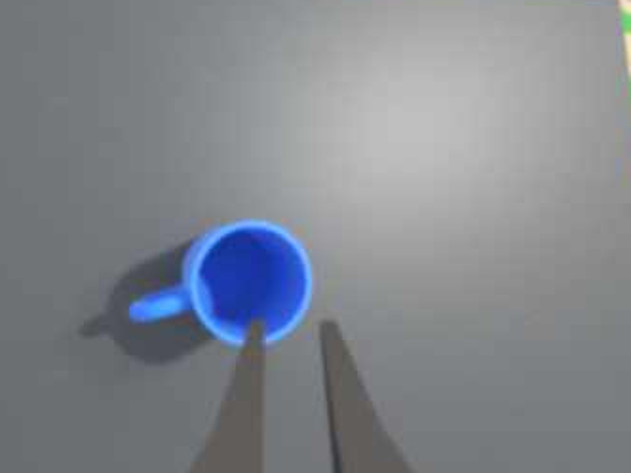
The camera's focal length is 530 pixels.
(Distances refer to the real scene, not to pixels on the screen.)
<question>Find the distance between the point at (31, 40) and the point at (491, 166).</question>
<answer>Just about 0.373 metres.</answer>
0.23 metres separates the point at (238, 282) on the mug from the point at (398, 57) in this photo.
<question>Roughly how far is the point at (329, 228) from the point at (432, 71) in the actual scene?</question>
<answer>Straight line: 0.166 metres.</answer>
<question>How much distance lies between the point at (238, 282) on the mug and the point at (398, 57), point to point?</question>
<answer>0.23 metres, as you mentioned.</answer>
